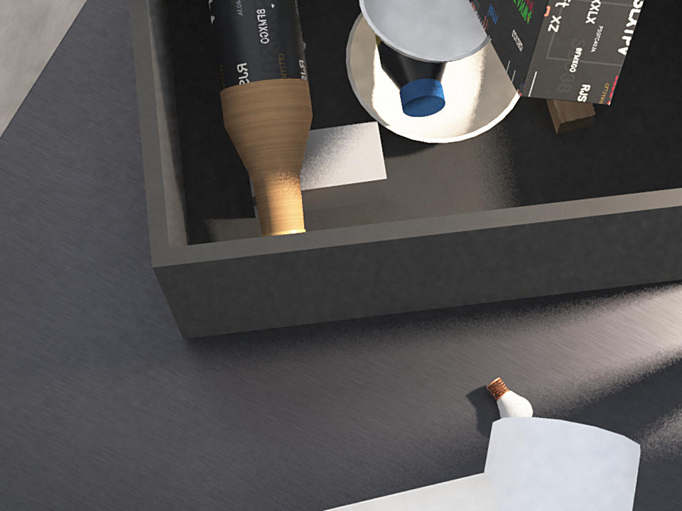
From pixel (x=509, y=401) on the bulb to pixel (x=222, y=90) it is 11 inches.
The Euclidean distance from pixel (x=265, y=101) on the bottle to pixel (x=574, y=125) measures 9 inches.
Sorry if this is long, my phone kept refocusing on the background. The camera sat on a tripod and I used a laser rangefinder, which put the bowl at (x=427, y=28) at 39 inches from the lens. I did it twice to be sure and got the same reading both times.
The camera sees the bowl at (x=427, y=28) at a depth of 39 inches.
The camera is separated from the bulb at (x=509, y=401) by 39 inches.
